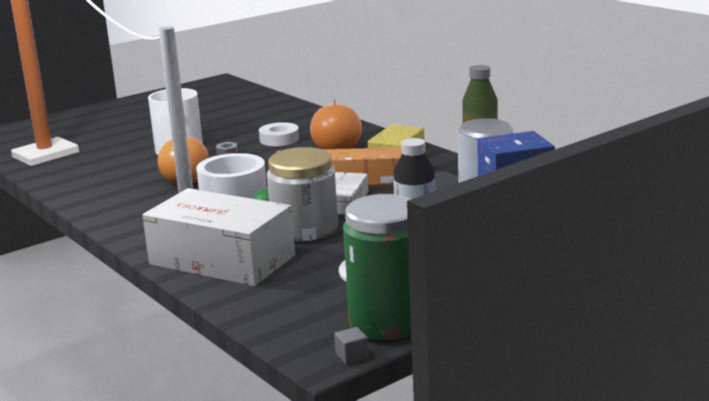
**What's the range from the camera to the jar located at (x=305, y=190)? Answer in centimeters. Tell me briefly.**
131.7 centimeters.

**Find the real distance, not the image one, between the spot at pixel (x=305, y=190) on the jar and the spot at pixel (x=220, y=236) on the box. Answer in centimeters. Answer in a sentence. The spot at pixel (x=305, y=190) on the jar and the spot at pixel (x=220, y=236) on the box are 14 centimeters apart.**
I get 14 centimeters.

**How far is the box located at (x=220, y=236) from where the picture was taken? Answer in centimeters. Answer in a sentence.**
It's 127 centimeters away.

